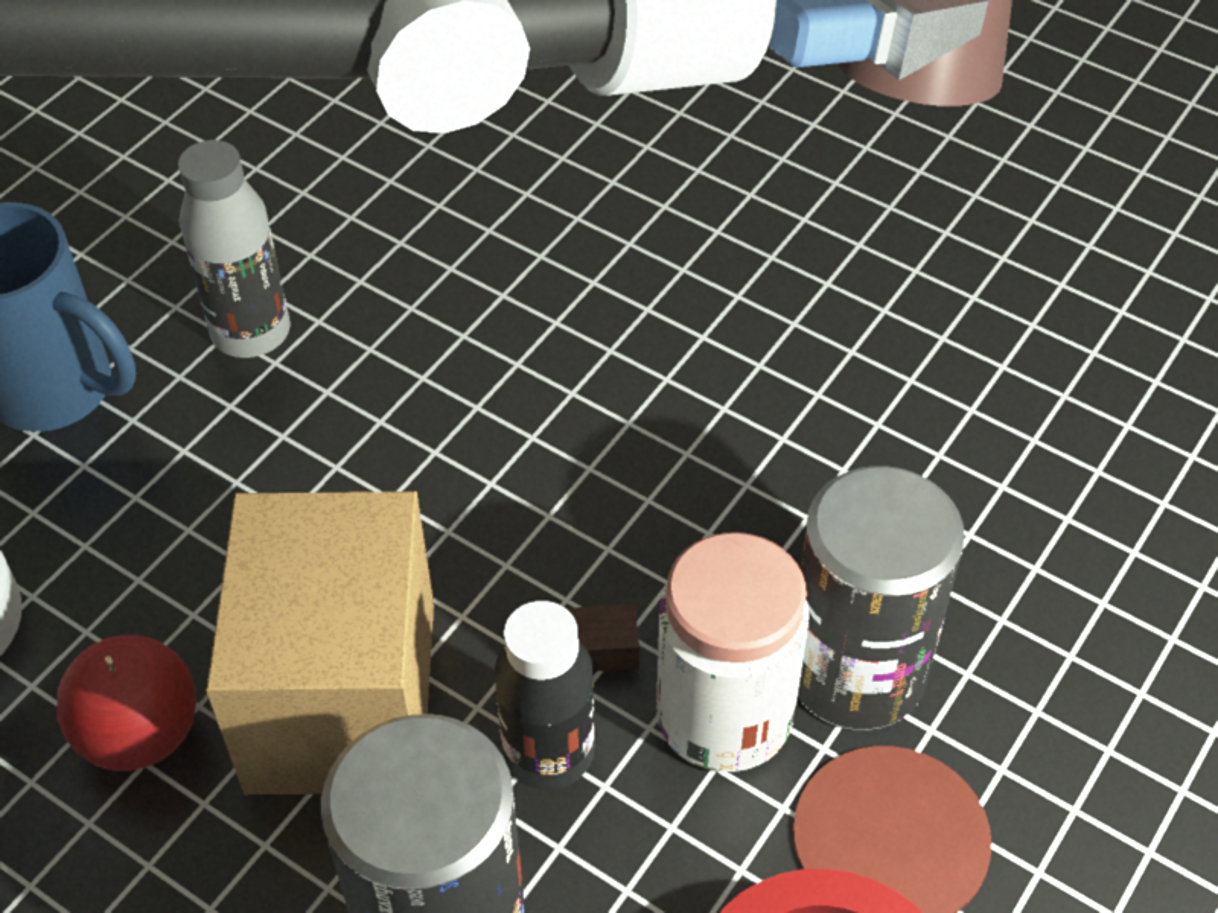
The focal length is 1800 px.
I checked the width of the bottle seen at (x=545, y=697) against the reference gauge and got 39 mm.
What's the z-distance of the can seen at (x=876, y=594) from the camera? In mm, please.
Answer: approximately 703 mm
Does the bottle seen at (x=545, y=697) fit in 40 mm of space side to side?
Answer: yes
